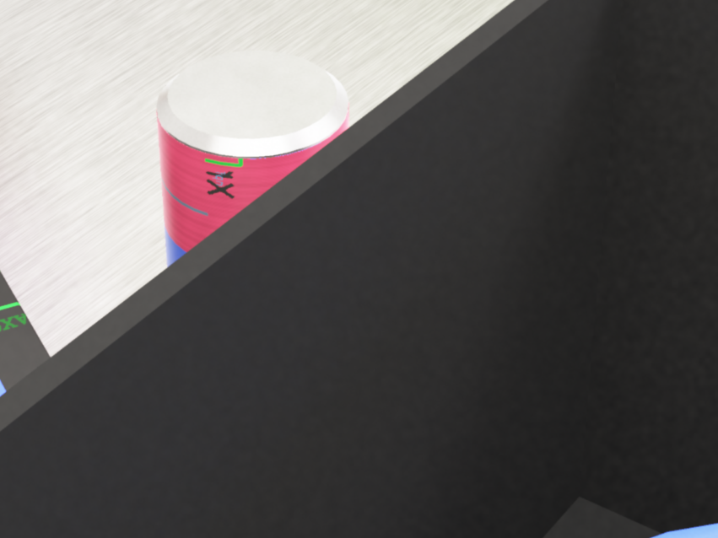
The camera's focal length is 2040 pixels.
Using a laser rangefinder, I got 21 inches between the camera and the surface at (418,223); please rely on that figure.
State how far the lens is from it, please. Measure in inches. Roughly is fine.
21
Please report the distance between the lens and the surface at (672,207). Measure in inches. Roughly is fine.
24
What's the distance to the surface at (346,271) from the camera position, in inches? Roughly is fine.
20
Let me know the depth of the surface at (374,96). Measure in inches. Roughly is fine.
37
